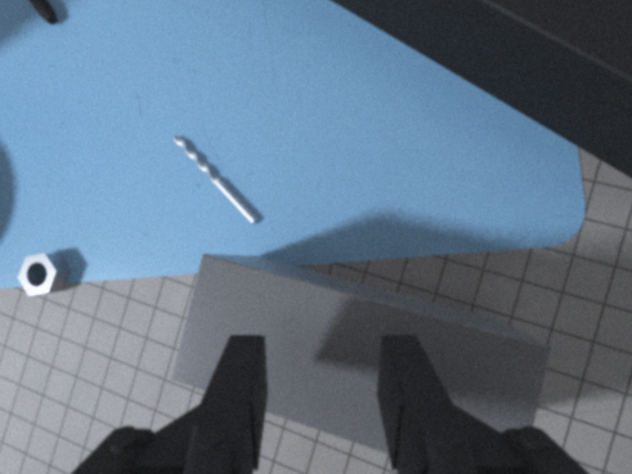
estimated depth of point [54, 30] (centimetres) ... 21.6
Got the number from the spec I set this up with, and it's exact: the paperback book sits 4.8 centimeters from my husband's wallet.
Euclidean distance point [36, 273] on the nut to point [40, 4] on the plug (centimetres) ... 14.1
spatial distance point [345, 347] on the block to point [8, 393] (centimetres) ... 19.7
